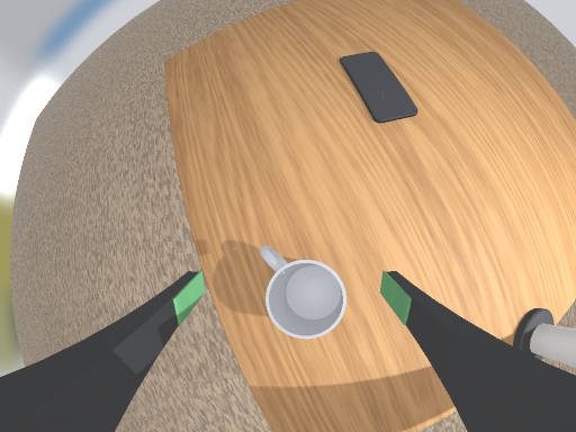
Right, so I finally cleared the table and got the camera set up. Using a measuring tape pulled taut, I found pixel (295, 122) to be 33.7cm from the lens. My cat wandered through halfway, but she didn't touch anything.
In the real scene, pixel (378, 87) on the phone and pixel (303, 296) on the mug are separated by 33.1cm, point to point.
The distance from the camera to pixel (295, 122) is 33.7cm.
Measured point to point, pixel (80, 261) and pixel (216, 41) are 171cm apart.
